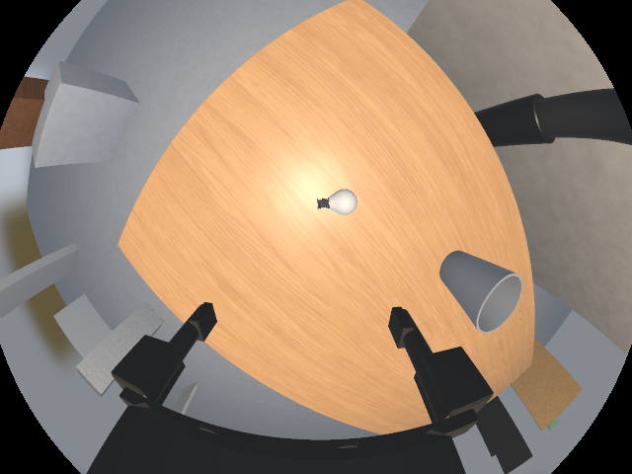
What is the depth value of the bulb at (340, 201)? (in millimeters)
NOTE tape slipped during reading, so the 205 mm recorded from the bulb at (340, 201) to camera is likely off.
about 193 mm
